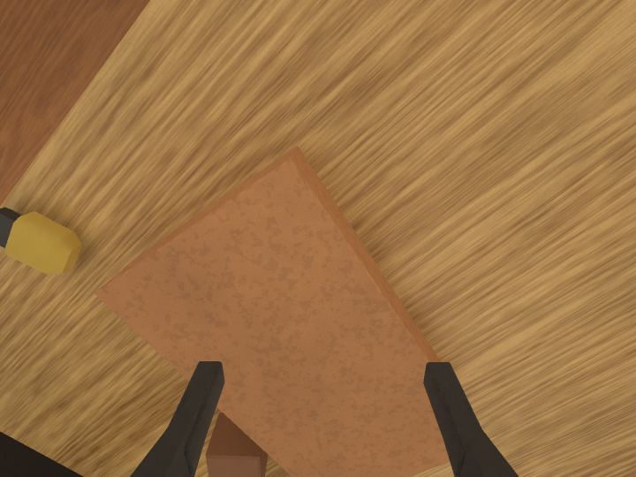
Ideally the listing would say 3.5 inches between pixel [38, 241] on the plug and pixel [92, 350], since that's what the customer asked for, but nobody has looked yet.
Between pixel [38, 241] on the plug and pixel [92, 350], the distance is 3 inches.
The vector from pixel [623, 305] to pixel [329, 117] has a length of 7.2 inches.
